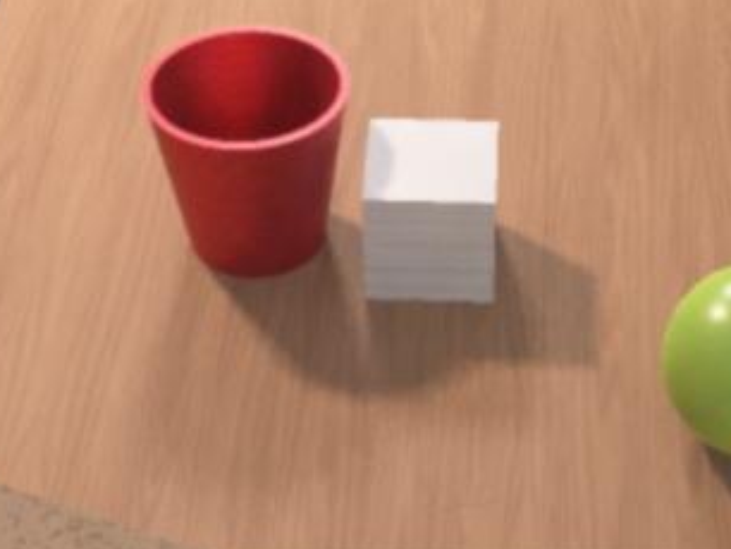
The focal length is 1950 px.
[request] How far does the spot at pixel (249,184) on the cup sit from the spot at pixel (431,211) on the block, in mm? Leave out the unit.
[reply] 78
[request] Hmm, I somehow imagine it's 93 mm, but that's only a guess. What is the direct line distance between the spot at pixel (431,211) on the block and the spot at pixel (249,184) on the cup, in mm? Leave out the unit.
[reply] 78
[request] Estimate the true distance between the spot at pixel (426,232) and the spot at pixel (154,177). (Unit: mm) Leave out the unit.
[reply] 161
